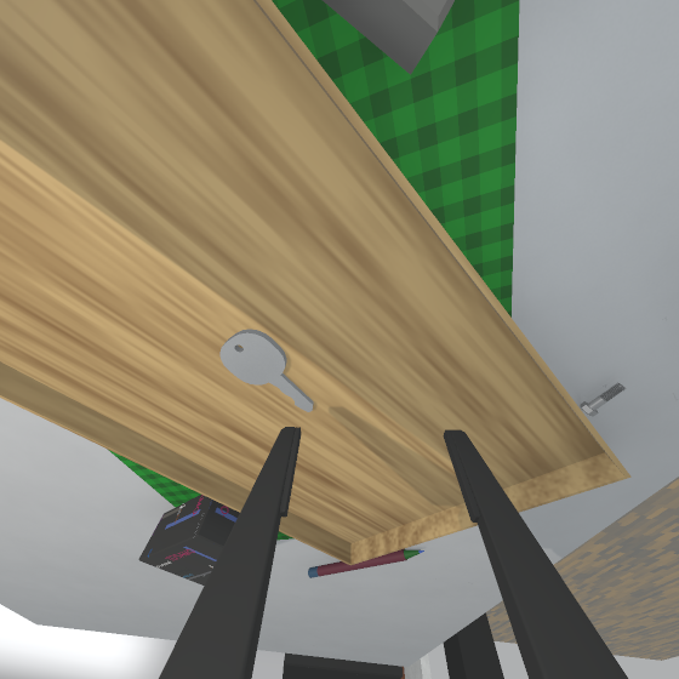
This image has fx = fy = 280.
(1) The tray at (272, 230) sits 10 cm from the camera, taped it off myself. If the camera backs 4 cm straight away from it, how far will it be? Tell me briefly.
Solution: Going by the figure you gave, it's 14 cm.
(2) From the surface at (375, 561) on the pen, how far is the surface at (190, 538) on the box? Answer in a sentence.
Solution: As the crow flies, the surface at (375, 561) on the pen to the surface at (190, 538) on the box is 16.2 cm.
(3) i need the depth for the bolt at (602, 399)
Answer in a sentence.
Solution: The distance between the lens and the bolt at (602, 399) is 13.5 cm.
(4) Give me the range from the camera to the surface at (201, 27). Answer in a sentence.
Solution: The camera is separated from the surface at (201, 27) by 7.3 cm.
